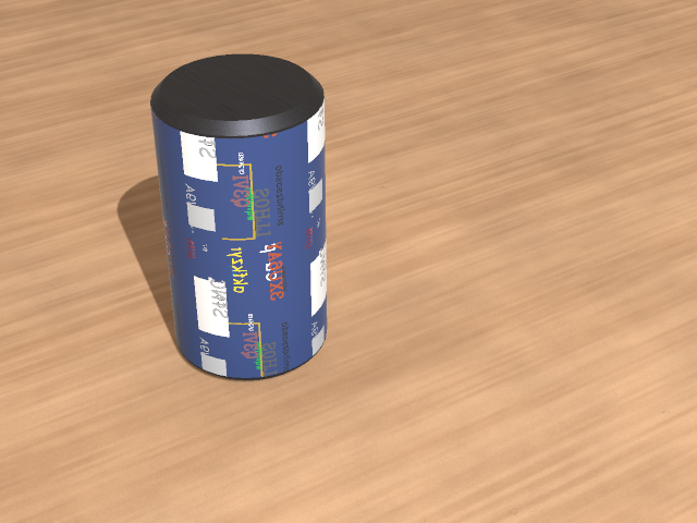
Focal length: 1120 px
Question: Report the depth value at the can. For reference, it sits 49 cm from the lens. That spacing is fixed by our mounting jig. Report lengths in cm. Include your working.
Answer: Depth ≈ 49.0 cm (your figure)
Answer: 49.0 cm
